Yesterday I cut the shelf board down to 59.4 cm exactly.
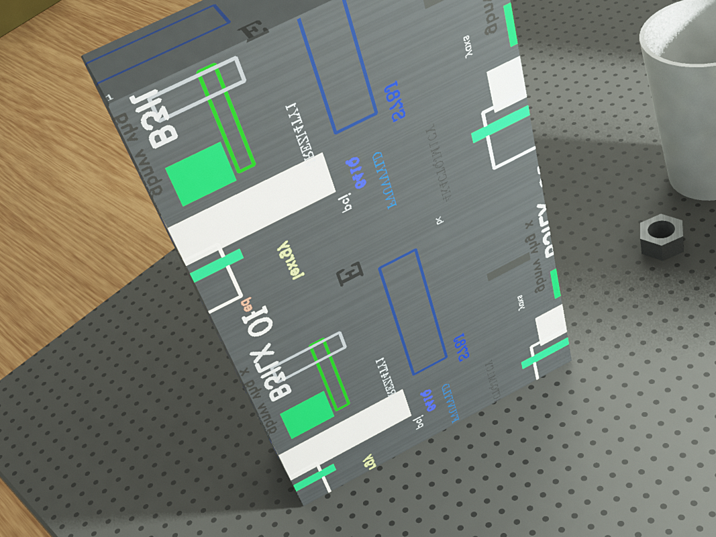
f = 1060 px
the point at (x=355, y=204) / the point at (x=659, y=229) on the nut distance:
26.9 cm
